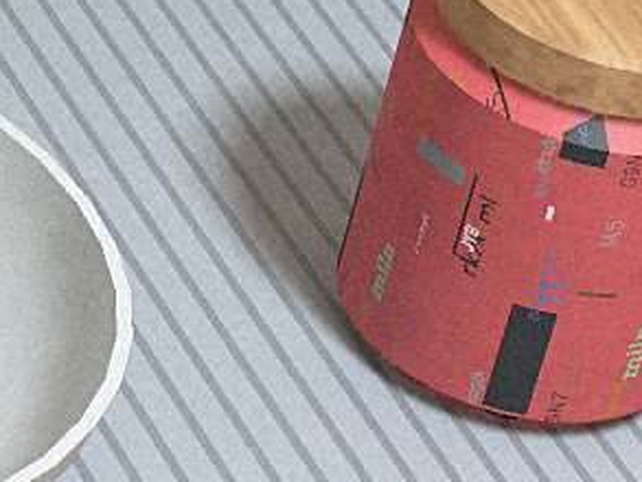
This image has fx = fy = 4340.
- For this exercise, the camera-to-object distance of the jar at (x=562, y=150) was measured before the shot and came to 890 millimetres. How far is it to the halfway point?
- 445 millimetres
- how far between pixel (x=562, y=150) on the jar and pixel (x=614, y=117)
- Roughly 13 millimetres
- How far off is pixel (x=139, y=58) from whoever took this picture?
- Roughly 1021 millimetres
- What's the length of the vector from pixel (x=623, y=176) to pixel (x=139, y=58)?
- Roughly 168 millimetres
